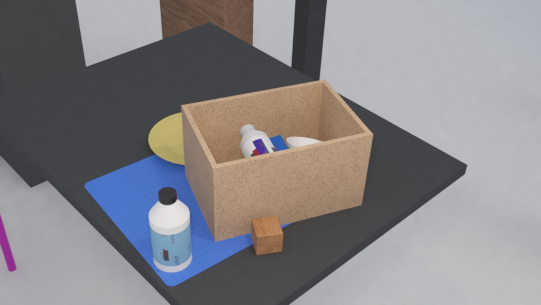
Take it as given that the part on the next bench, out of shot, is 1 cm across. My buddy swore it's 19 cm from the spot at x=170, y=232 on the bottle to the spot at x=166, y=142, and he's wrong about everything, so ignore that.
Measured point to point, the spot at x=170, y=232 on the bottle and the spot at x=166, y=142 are 38 cm apart.
